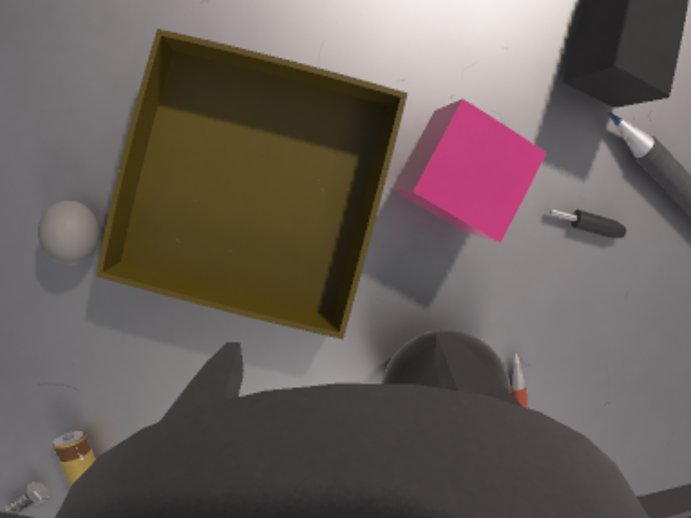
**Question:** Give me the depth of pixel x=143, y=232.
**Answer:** 28.8 cm

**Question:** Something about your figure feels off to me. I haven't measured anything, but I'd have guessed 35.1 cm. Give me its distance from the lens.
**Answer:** 28.8 cm

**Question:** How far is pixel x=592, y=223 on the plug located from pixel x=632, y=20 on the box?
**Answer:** 11.5 cm

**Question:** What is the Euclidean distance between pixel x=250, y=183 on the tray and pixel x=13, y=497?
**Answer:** 25 cm

